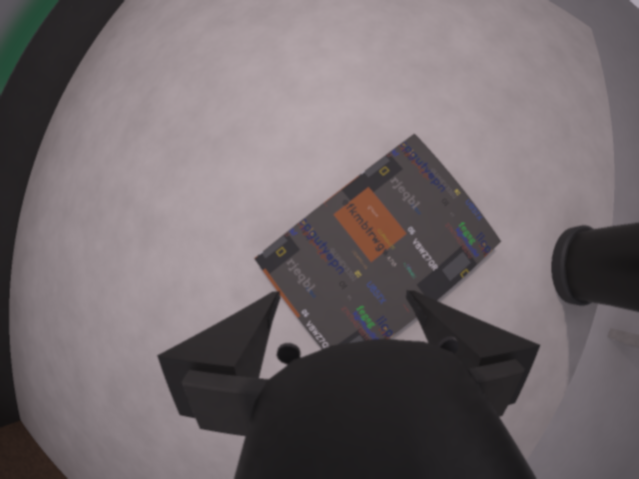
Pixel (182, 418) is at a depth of 270 mm.
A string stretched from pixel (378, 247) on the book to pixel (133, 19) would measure 643 mm.
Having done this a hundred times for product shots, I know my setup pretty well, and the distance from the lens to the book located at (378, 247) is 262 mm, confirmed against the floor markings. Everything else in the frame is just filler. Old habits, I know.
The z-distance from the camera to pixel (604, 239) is 172 mm.
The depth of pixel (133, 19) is 386 mm.
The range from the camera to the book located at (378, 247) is 262 mm.
